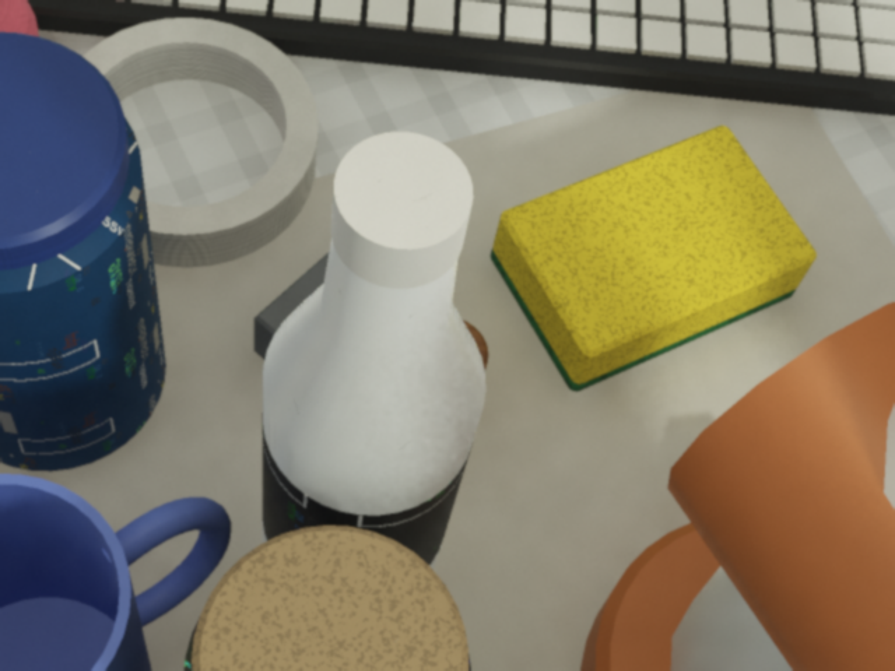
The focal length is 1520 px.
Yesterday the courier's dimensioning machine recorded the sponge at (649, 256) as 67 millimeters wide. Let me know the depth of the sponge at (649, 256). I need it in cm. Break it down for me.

Actual size = 6.7 cm, as given
Endpoints: (614, 166), (691, 340)
Size in the image = sqrt((691 - 614)^2 + (340 - 166)^2) = 190 px
Depth = focal length * actual size / size in the image = 1520 * 6.7 / 190 = 53.6 cm
